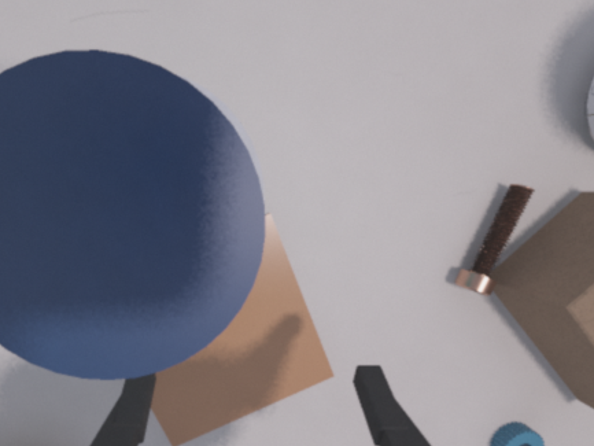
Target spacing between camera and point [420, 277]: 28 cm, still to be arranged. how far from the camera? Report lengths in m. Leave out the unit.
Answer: 0.202
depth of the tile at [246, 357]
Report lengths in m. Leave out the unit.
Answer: 0.18
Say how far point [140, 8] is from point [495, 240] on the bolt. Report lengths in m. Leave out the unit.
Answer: 0.175
